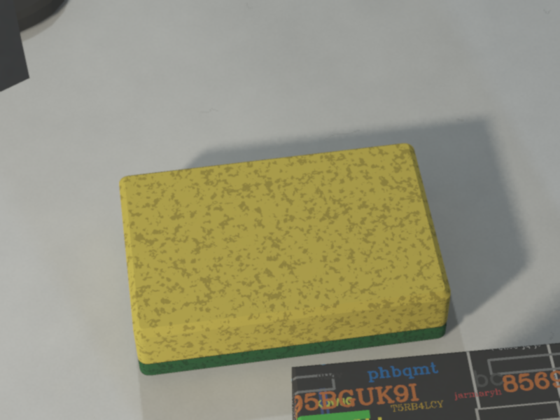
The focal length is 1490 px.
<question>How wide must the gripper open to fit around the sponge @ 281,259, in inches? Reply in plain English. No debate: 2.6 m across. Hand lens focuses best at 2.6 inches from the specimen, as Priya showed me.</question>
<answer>It looks closer to 2.6 inches, so I'd double-check that 2.6 m.</answer>
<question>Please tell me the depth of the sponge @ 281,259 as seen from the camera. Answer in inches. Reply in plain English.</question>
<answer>Looks like 17.8 inches.</answer>
